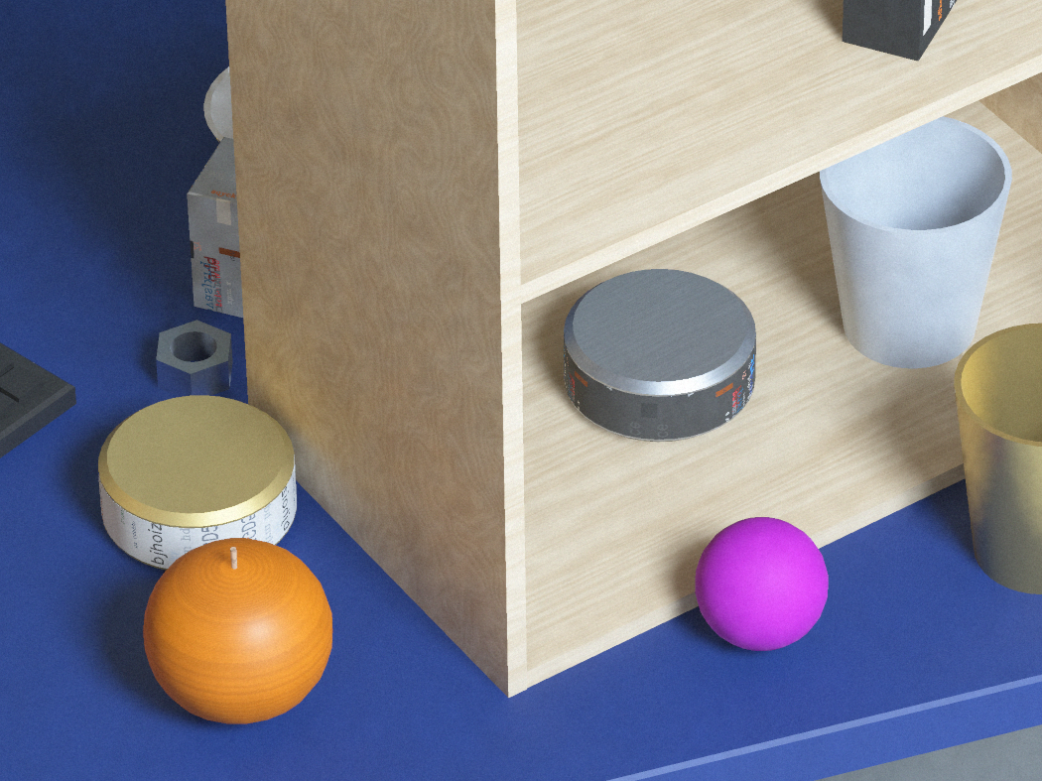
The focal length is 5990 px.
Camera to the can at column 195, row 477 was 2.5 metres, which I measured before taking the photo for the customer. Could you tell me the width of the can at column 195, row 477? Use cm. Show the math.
Distance from the camera: about 250.0 cm (as stated)
Edge pixels: (100, 499), (293, 455)
Span in pixels = sqrt((293 - 100)^2 + (499 - 455)^2) = 198 px
True span = distance from the camera * span in pixels / focal length = 250.0 * 198 / 5990 = 8.3 cm
